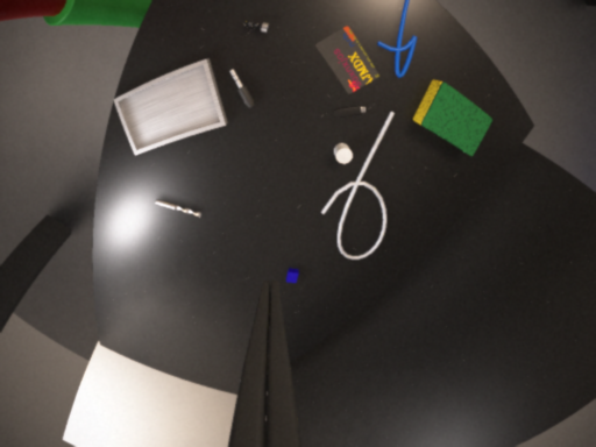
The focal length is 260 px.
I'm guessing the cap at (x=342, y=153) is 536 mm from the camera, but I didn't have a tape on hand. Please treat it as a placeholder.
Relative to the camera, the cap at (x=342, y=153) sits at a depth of 369 mm.
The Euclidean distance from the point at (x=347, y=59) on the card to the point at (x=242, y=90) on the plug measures 150 mm.
